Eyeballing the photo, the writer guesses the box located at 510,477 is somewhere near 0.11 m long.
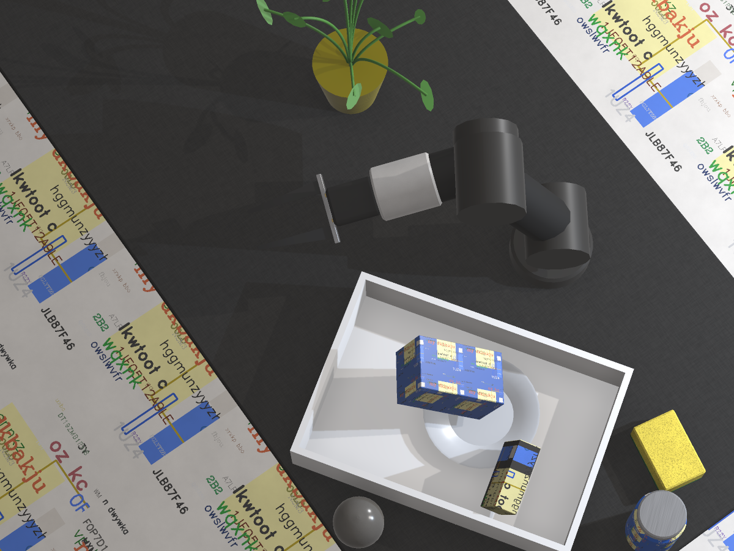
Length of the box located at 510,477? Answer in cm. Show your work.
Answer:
Depth ≈ 246.7 cm
Edge pixels: (497, 513), (524, 441)
Size in the image = sqrt((524 - 497)^2 + (513 - 441)^2) = 77 px
Focal length ≈ 1930 px
Actual size = depth * size in the image / focal length = 246.7 * 77 / 1930 = 9.8 cm
